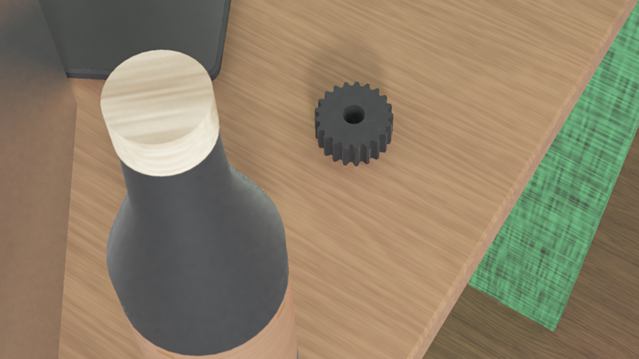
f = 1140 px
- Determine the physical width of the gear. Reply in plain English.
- I'd estimate 37 millimetres.
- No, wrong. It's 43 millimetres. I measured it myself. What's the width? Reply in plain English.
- I'll go with the given 43 millimetres.
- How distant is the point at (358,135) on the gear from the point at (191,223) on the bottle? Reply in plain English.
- Straight line: 251 millimetres.
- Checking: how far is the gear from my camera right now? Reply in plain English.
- 631 millimetres from the camera.
